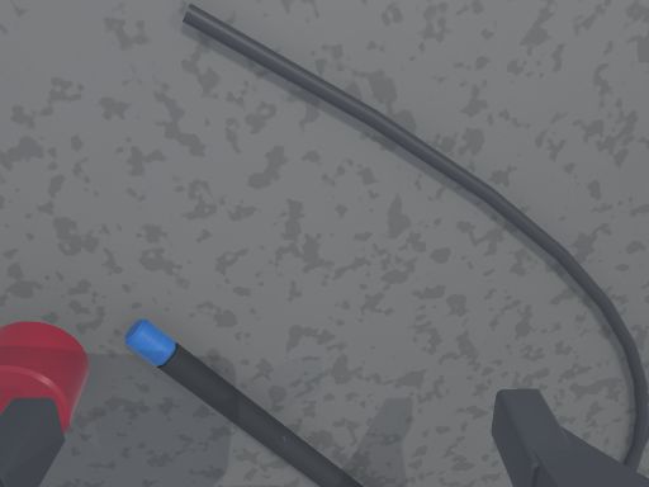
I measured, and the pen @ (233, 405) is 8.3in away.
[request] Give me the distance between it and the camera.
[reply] 8.3in
